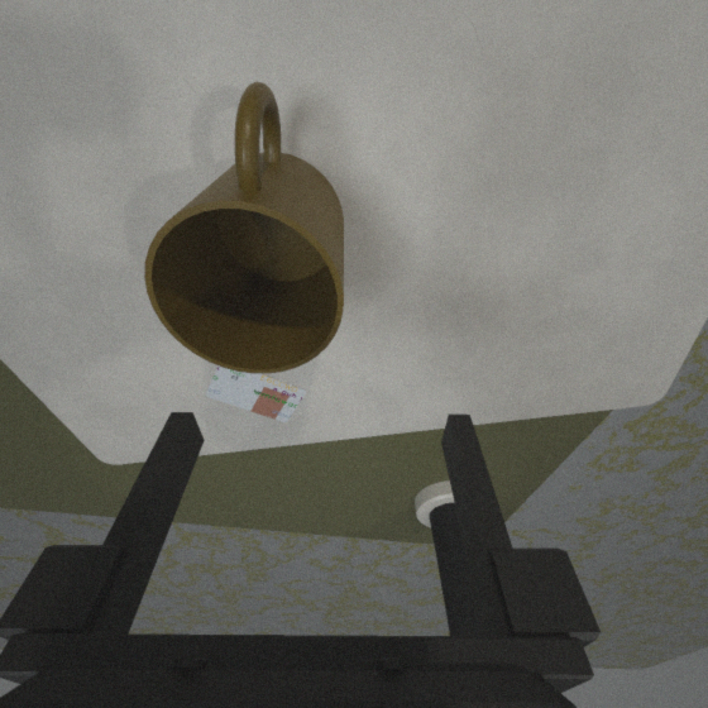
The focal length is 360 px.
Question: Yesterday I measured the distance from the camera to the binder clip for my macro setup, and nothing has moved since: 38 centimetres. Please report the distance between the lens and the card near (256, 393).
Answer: 36 centimetres.

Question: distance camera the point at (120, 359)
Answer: 33 centimetres.

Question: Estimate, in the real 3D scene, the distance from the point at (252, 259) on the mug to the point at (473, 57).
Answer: 18 centimetres.

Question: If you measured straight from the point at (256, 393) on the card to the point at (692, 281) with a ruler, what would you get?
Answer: 39 centimetres.

